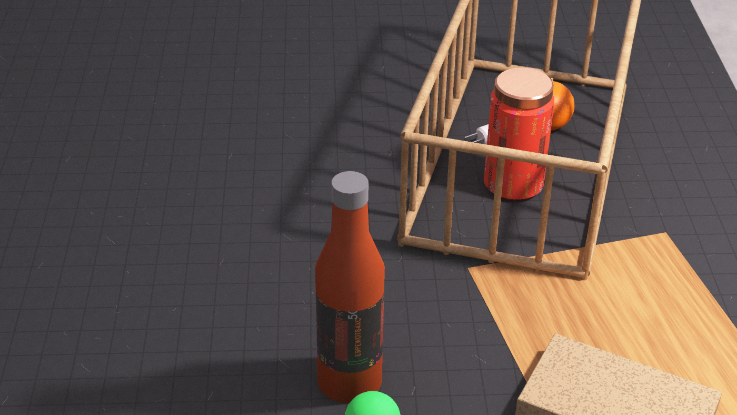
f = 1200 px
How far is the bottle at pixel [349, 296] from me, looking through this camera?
1013 mm.
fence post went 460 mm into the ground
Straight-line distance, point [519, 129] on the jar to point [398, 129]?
213 mm.
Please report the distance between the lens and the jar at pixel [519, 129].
1266 mm.
